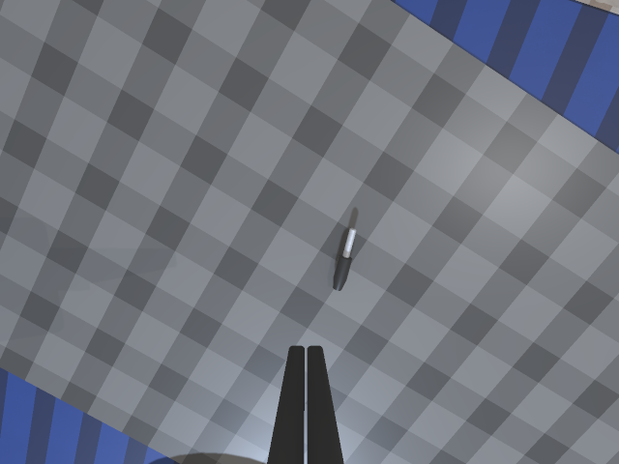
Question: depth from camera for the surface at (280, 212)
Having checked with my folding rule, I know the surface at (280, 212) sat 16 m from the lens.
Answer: I think there's been a mix-up: it looks like 0.218 m, not 16 m.

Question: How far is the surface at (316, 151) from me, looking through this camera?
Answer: 0.209 m

